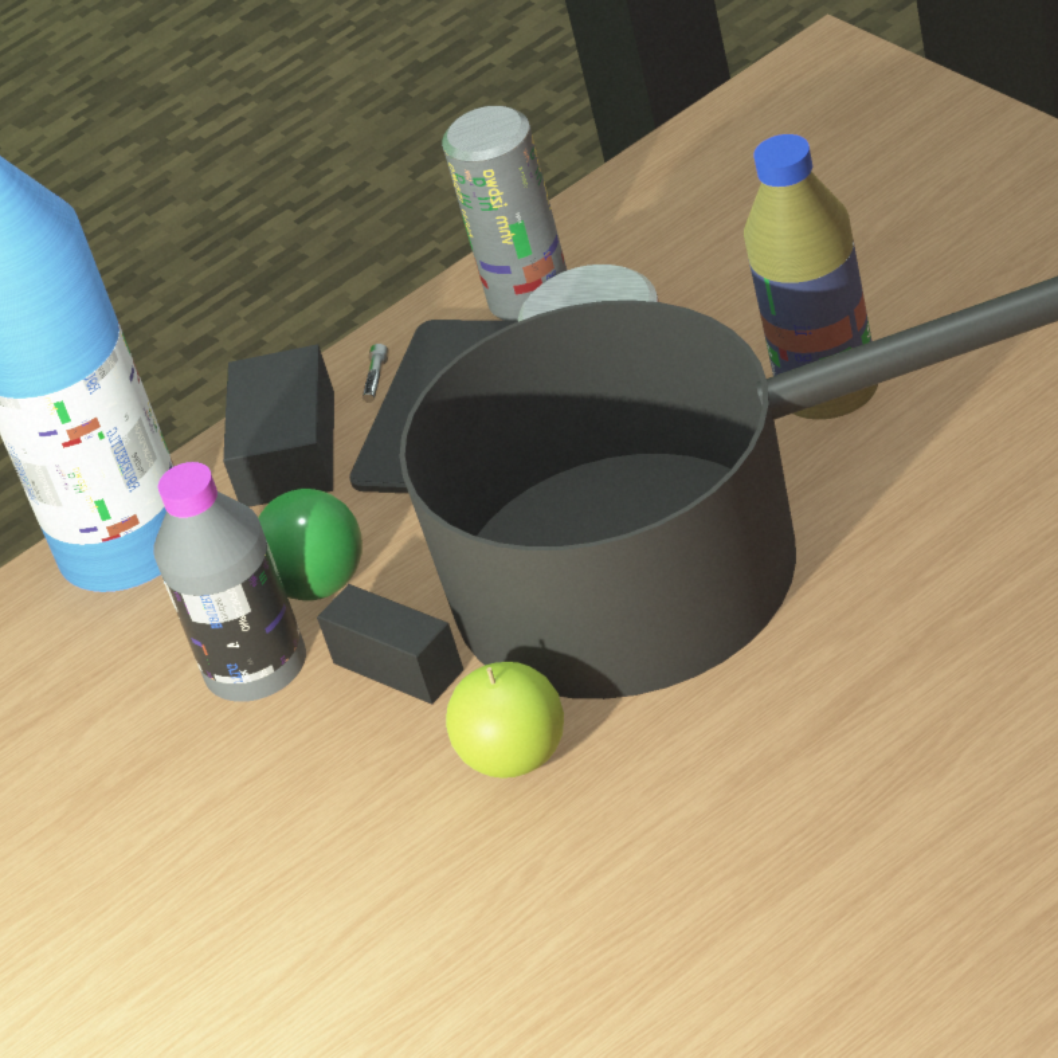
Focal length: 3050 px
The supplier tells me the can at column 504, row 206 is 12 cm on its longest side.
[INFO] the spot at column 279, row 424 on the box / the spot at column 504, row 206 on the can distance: 19 cm.
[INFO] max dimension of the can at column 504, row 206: 12 cm.
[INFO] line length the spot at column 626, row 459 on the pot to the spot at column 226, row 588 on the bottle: 27 cm.
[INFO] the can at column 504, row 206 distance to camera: 185 cm.
